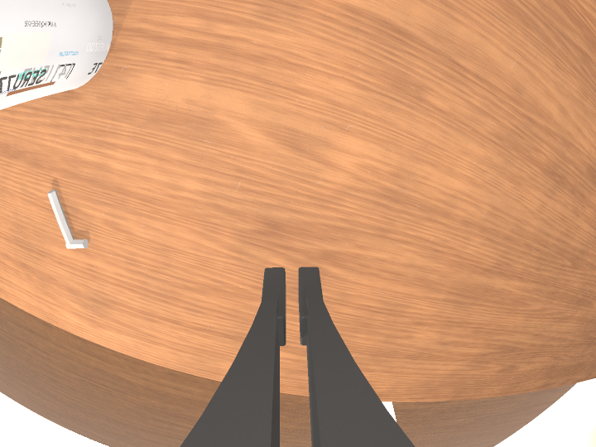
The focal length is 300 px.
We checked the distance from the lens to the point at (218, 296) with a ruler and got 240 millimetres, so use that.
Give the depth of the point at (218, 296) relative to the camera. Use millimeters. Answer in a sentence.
The distance between the lens and the point at (218, 296) is 240 millimetres.

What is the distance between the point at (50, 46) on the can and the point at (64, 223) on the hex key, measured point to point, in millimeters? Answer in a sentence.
The point at (50, 46) on the can and the point at (64, 223) on the hex key are 155 millimetres apart.

